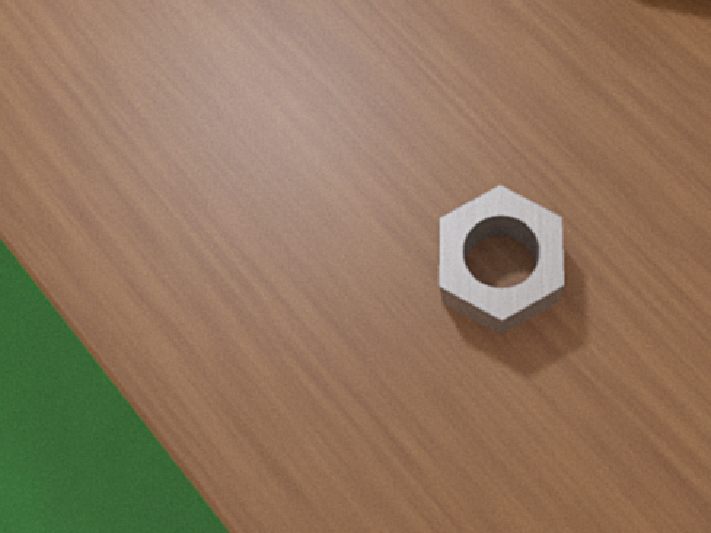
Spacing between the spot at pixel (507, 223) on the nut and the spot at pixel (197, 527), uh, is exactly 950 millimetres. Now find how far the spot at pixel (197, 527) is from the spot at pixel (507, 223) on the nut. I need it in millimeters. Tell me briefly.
I'll go with the given 950 millimetres.
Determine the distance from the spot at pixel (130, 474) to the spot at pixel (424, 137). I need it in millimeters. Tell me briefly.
It comes to 961 millimetres.
